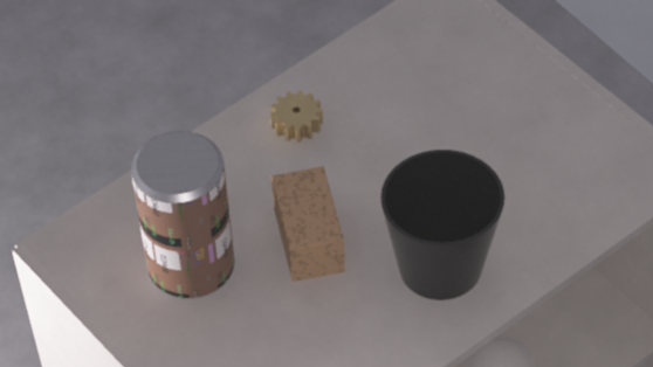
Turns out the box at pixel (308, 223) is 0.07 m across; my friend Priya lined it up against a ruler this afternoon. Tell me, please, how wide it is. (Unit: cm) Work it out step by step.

Real size: about 7.0 cm (given)
So the width is 7.0 cm.
